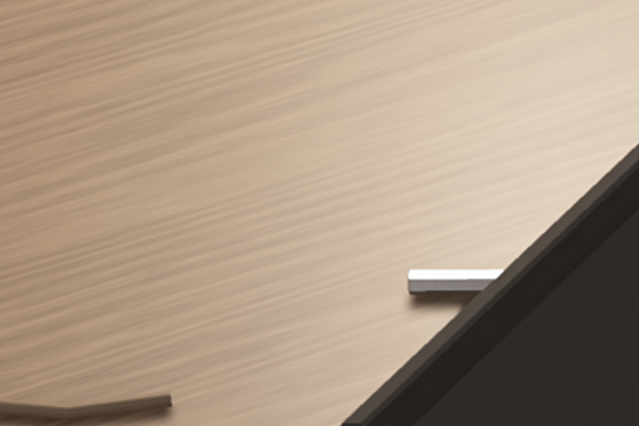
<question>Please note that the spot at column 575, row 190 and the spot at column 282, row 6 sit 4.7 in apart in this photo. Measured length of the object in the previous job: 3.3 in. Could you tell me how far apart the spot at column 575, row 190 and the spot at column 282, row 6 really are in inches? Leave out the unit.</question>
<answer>4.7</answer>
